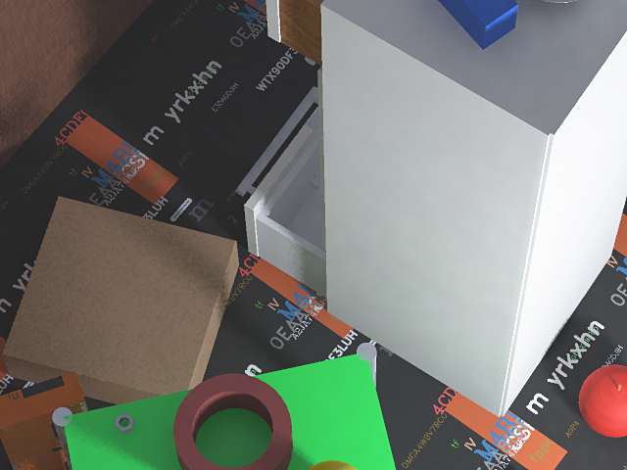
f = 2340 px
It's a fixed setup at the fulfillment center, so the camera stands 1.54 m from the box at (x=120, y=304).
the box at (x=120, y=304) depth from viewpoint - 1.54 m.
